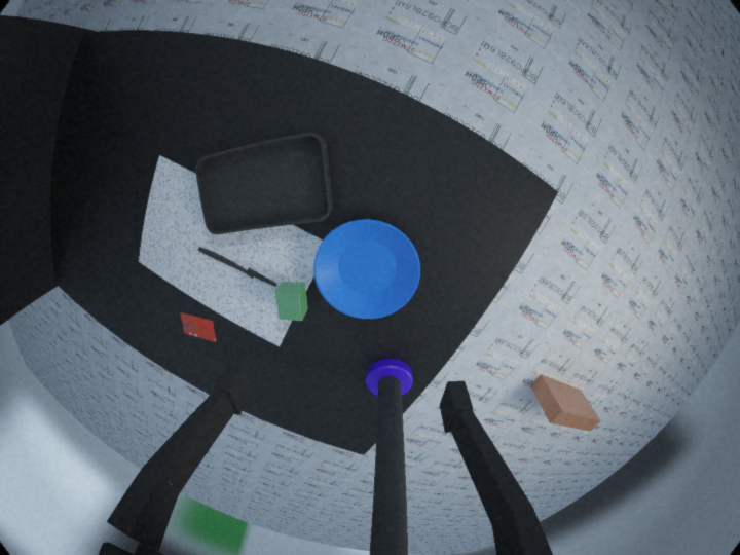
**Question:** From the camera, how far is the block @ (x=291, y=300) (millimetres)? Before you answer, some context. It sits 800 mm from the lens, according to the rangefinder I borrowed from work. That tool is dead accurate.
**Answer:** 800

